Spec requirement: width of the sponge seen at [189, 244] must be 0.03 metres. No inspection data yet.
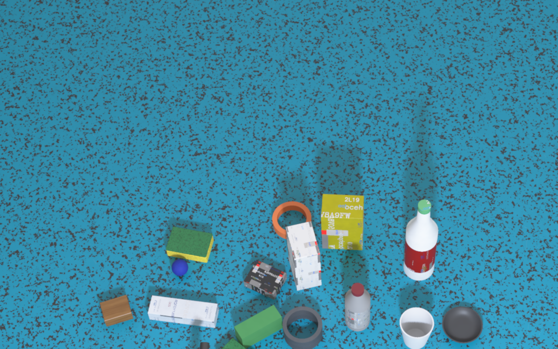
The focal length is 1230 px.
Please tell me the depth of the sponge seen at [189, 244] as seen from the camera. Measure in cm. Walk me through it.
Physical size ≈ 7.5 cm
Edge pixels: (187, 258), (192, 230)
Size in pixels = sqrt((192 - 187)^2 + (258 - 230)^2) = 28 px
Distance from the camera = focal length * physical size / size in pixels = 1230 * 7.5 / 28 = 329.5 cm
